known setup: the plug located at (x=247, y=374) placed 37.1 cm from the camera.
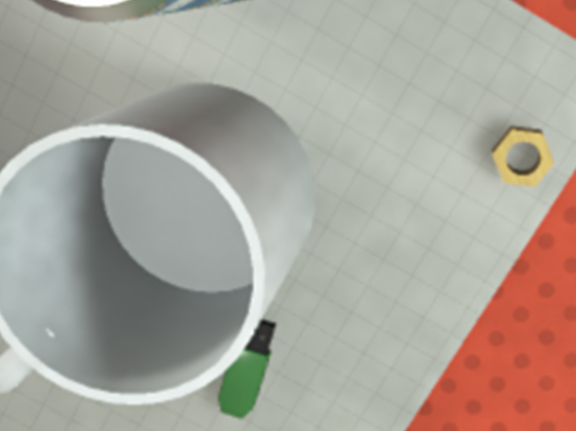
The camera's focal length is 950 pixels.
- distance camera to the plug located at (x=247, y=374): 37.1 cm.
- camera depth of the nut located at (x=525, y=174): 33.2 cm.
